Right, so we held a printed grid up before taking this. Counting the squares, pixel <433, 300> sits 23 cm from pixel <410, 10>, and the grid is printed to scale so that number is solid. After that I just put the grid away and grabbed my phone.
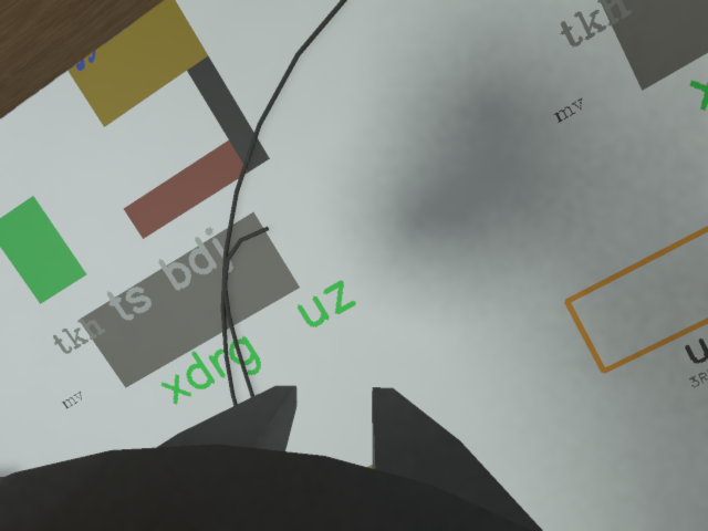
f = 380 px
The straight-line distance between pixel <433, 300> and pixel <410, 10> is 23 cm.
